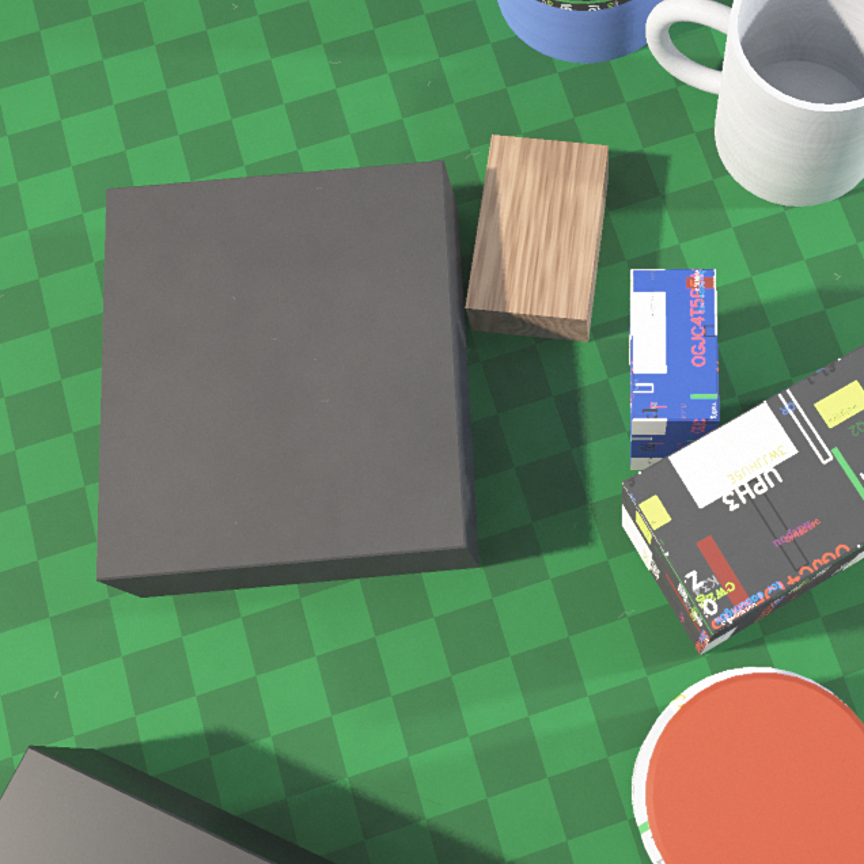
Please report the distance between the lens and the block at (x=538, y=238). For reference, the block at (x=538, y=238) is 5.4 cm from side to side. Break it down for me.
Real size = 5.4 cm (from the question)
Edges: (477, 230), (599, 245)
Size in pixels = √((599 - 477)² + (245 - 230)²) = 123 px
Focal length ≈ 1200 px
Distance from the camera = focal length × real size / size in pixels = 1200 × 5.4 / 123 = 52.7 cm
